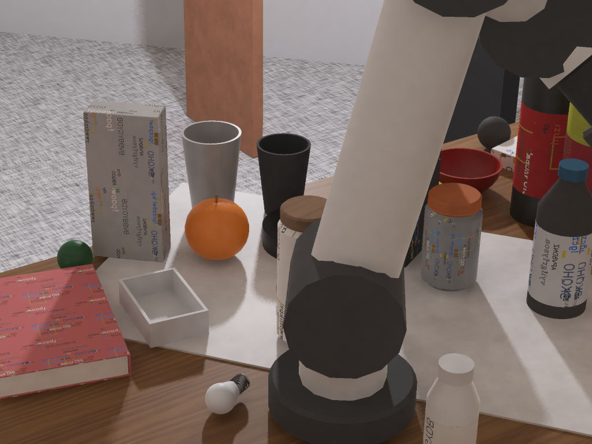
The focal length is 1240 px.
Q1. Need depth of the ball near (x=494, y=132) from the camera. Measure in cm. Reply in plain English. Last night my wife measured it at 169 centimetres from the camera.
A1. Depth: 169 cm.

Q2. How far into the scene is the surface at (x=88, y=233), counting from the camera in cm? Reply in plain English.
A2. The camera is 332 cm from the surface at (x=88, y=233).

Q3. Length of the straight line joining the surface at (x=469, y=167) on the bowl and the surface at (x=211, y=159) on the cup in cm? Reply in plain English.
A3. I get 36.9 cm.

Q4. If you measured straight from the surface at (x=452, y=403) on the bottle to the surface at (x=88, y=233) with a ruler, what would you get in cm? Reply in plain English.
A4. 239.2 cm

